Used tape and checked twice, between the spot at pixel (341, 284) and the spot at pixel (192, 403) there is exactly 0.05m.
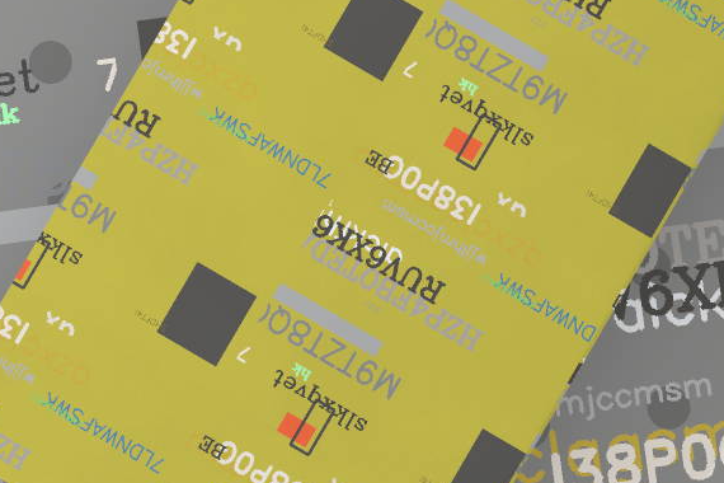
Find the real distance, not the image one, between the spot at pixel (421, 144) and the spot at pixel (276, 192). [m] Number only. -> 0.04
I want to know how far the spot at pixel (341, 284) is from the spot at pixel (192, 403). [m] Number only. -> 0.05
